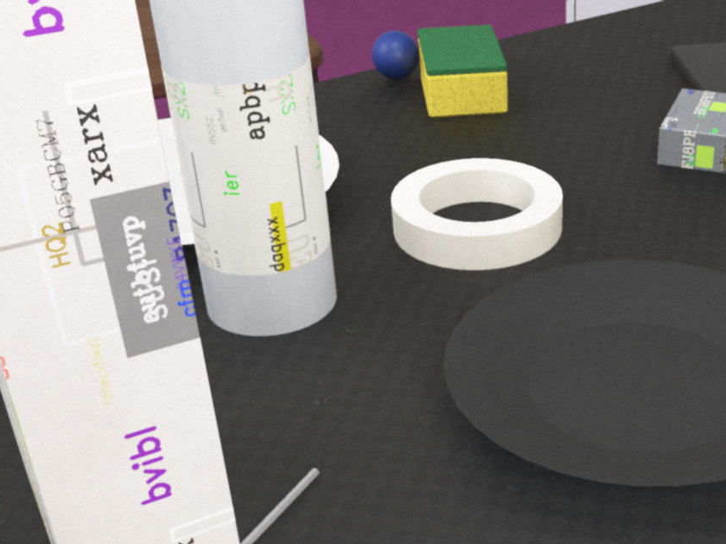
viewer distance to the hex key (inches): 21.1
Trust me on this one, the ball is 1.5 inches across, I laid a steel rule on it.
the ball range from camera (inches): 37.7
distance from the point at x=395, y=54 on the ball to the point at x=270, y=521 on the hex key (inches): 21
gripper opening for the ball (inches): 1.5
